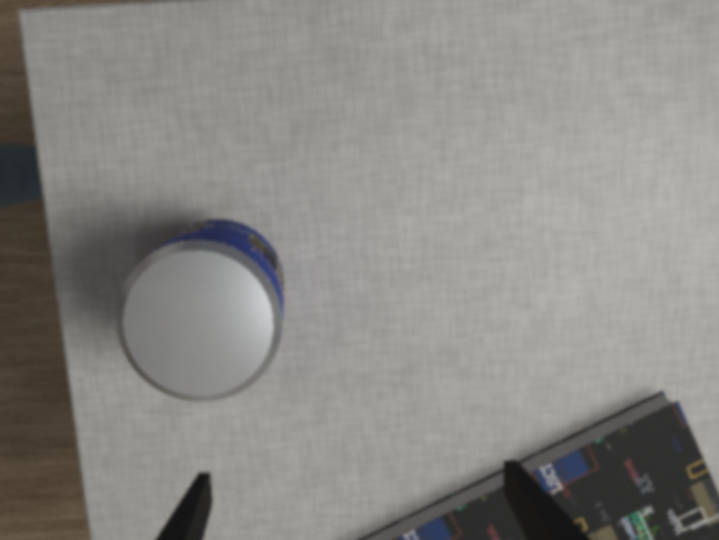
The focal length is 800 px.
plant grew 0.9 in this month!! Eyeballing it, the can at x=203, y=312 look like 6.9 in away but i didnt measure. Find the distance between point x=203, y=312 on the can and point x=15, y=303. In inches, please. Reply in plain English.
They're about 42 in apart.
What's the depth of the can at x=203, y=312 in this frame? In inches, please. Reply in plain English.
It's roughly 13.6 in from the lens.
